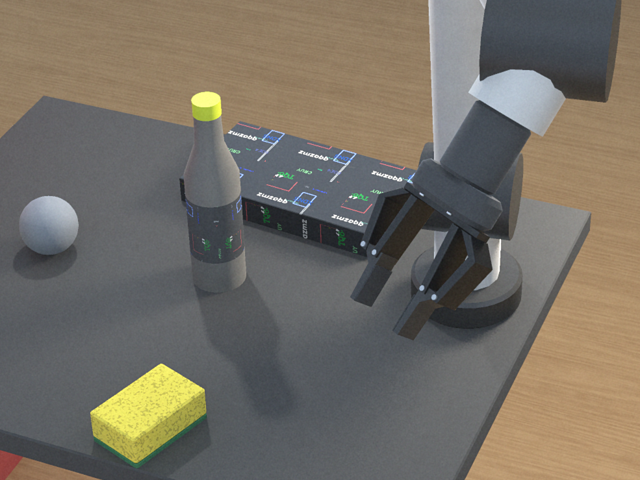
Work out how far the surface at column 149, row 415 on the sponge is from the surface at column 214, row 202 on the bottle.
0.26 meters.

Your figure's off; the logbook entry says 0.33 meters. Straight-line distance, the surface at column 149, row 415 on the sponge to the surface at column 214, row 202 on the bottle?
0.33 meters.

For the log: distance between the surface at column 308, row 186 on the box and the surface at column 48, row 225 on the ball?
0.38 meters.

